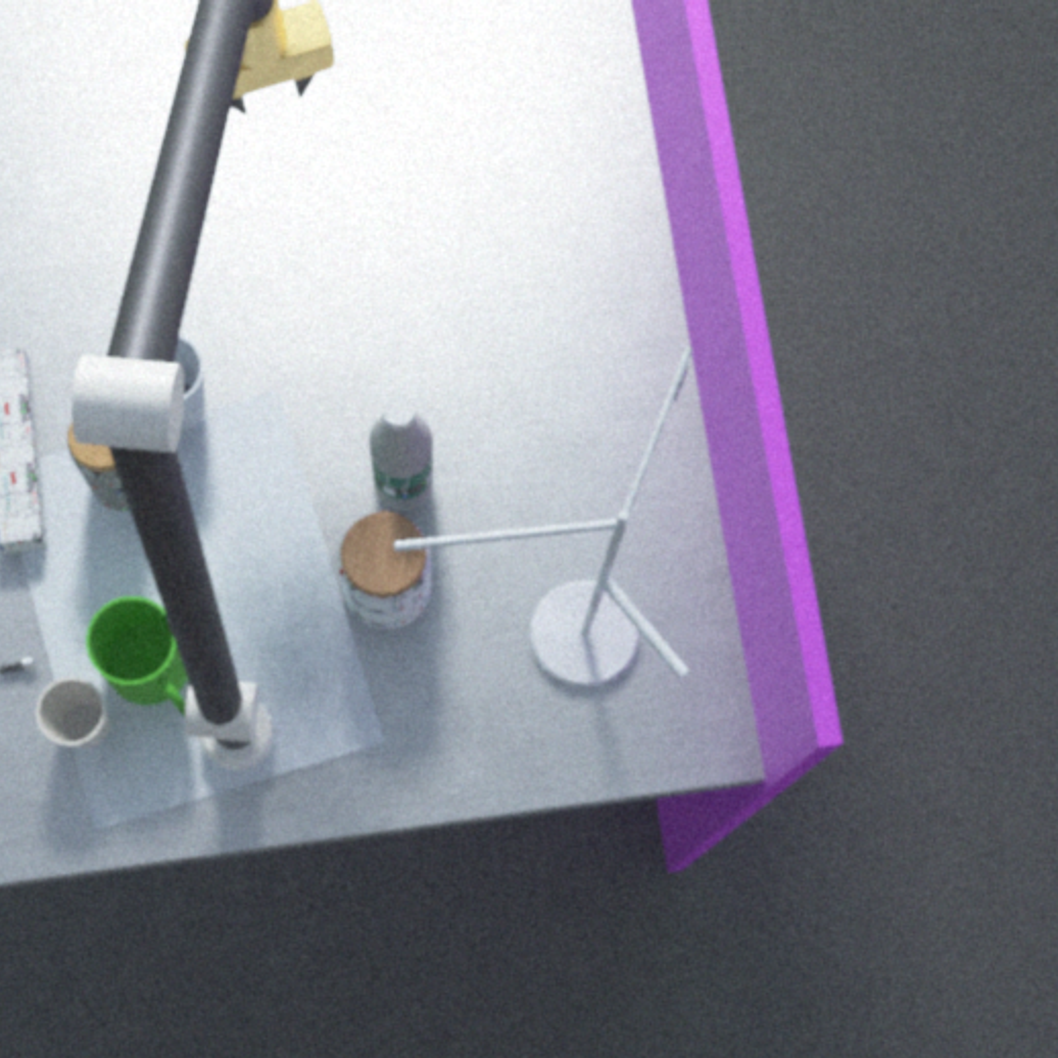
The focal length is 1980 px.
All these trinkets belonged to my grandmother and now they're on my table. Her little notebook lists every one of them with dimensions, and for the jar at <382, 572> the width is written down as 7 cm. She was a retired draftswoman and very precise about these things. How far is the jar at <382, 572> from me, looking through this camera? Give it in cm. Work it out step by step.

True size = 7.0 cm (given)
Opposite edges: (340, 570), (429, 570)
Size in pixels = 429 - 340 = 89 px
Depth = focal length * true size / size in pixels = 1980 * 7.0 / 89 = 155.7 cm
